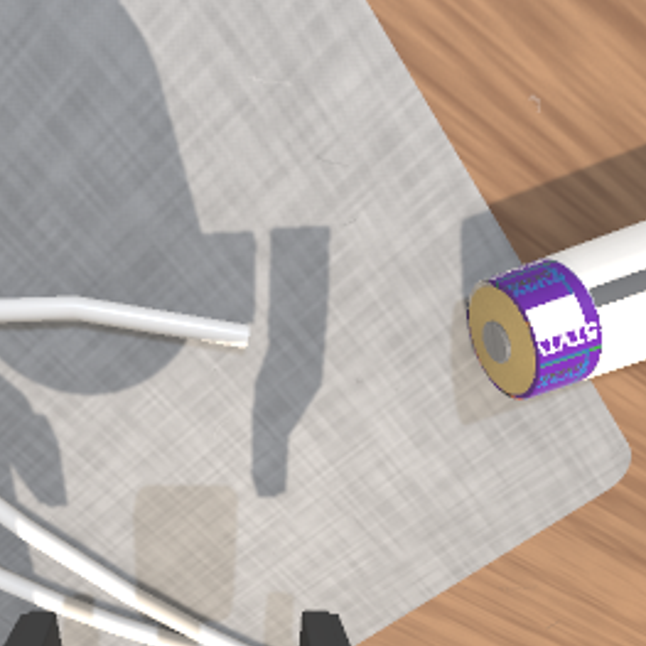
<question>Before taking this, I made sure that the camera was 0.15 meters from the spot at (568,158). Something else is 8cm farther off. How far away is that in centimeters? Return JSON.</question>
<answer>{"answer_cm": 23}</answer>
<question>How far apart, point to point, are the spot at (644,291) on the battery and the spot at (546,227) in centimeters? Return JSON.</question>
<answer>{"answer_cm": 3.3}</answer>
